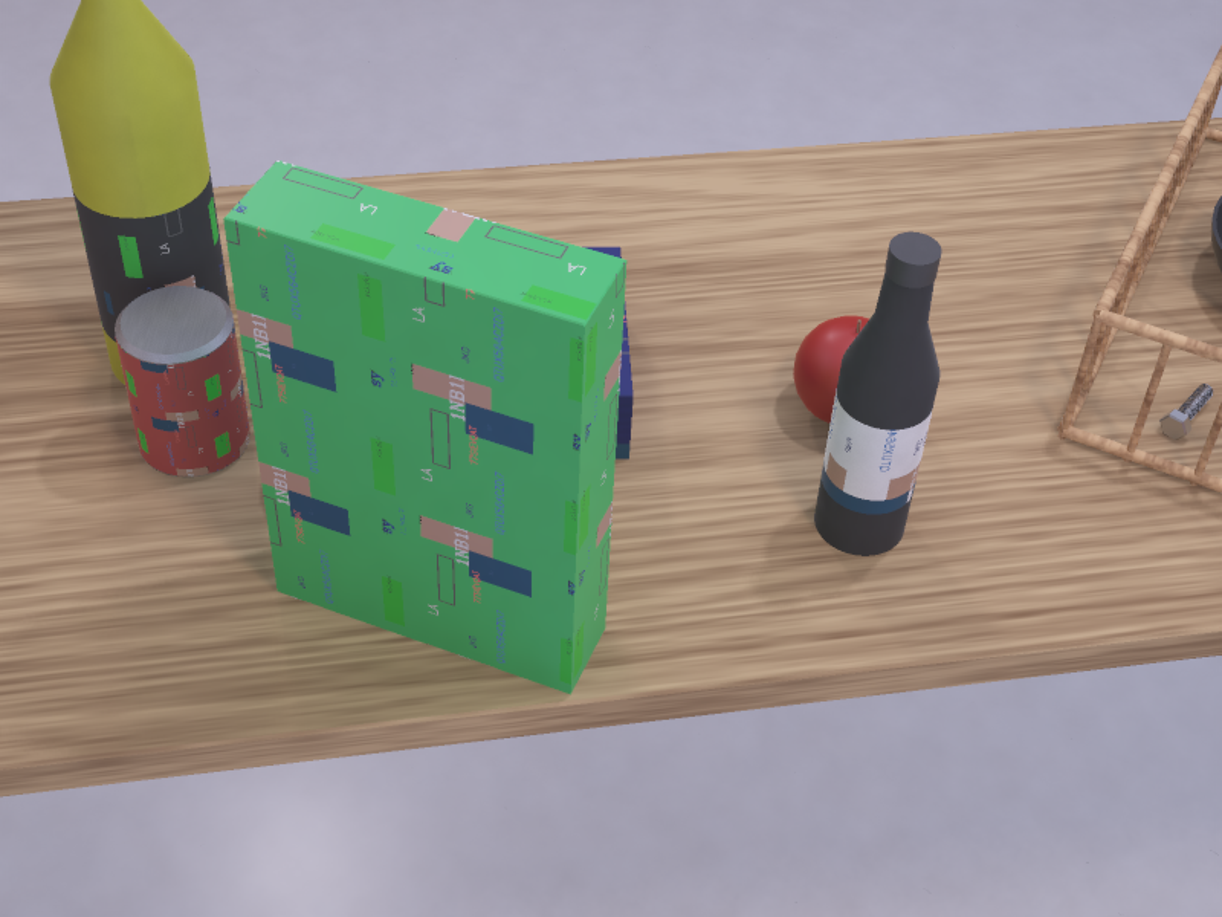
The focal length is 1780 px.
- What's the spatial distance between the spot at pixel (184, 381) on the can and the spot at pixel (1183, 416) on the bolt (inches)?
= 26.6
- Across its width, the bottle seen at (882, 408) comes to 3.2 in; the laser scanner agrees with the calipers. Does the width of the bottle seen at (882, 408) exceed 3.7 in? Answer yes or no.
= No
